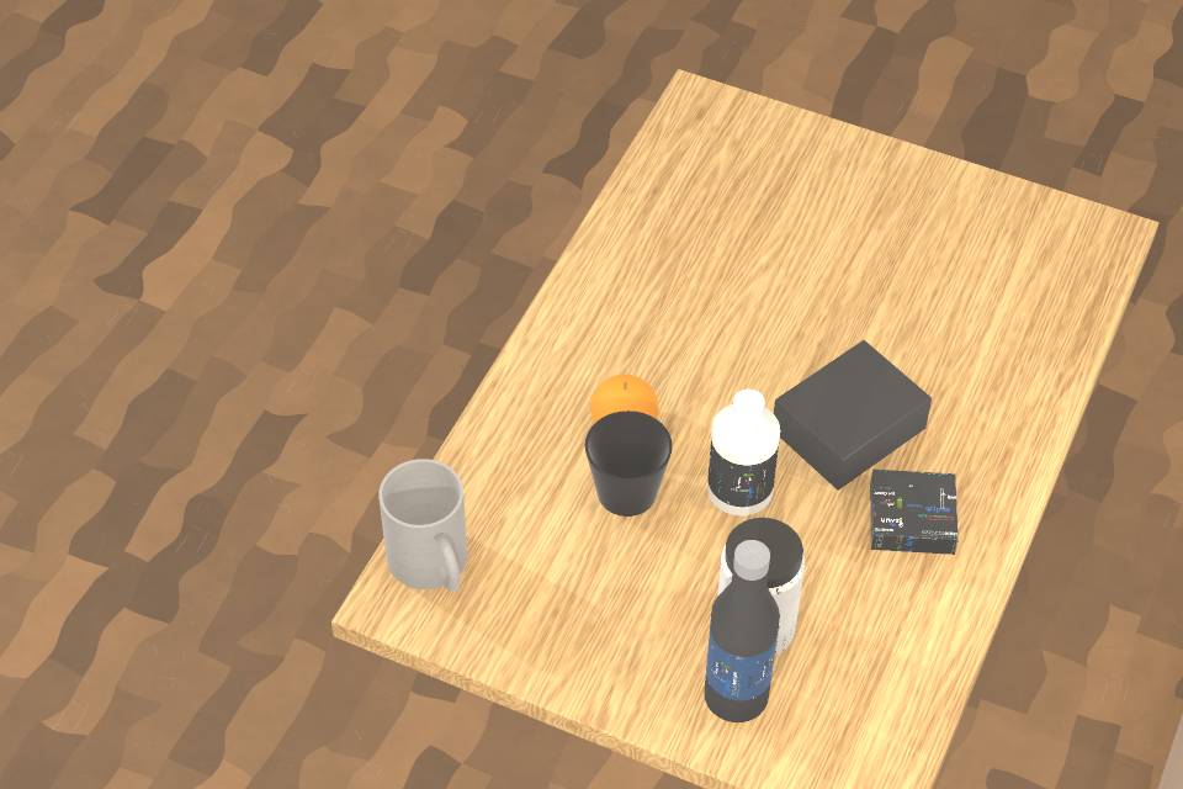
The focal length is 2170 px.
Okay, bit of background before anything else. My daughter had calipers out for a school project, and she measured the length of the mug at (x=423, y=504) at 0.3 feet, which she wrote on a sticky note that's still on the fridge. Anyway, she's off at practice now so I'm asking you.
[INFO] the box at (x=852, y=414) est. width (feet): 0.3
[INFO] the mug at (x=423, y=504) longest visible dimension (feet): 0.3
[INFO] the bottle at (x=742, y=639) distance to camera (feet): 4.5
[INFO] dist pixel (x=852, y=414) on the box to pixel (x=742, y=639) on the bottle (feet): 0.8
